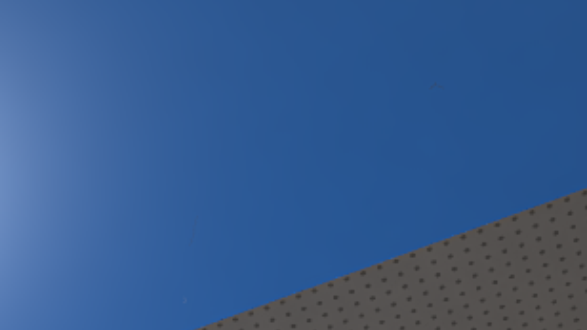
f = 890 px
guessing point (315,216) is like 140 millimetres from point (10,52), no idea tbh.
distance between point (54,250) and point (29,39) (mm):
91
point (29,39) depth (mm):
305
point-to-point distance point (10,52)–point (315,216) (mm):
137
